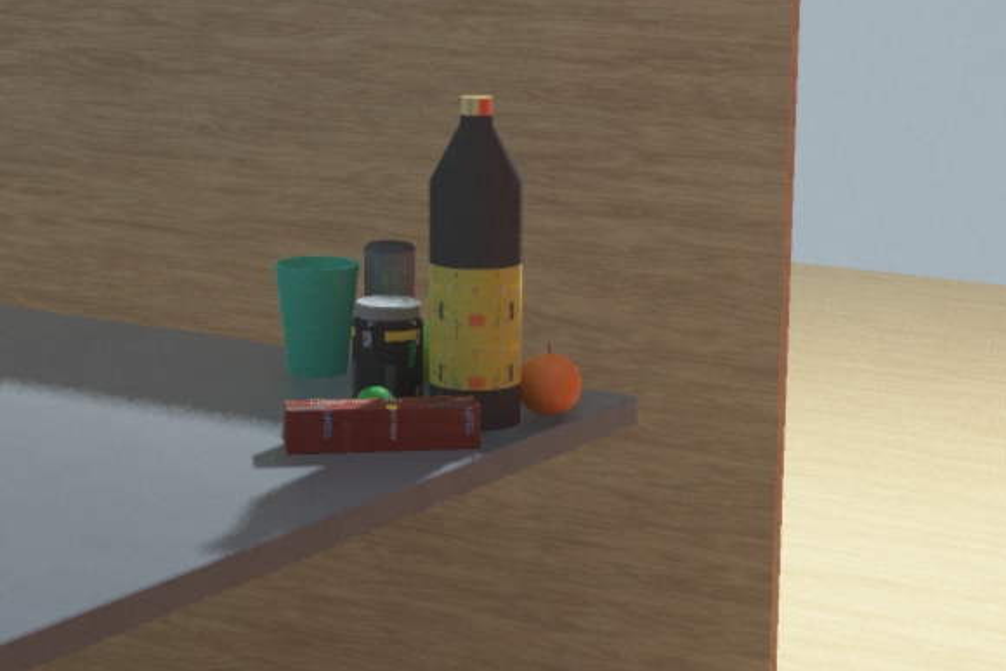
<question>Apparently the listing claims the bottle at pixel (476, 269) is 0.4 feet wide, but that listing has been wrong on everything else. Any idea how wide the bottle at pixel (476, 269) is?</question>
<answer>~0.3 feet</answer>
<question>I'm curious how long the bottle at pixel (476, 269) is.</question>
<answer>~0.9 feet</answer>
